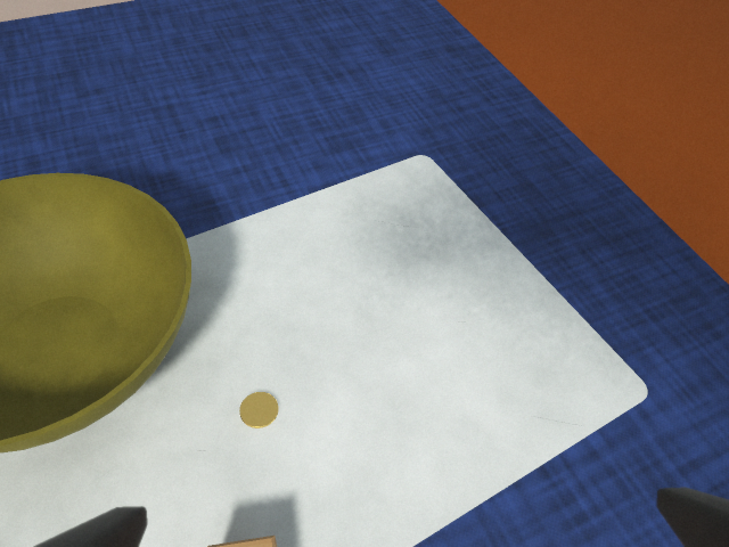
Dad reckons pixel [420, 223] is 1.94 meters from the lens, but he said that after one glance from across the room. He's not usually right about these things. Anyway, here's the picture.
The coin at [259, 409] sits 0.36 meters from the camera.
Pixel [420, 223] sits 0.46 meters from the camera.
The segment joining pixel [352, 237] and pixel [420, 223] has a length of 0.05 meters.
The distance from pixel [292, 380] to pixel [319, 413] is 0.03 meters.
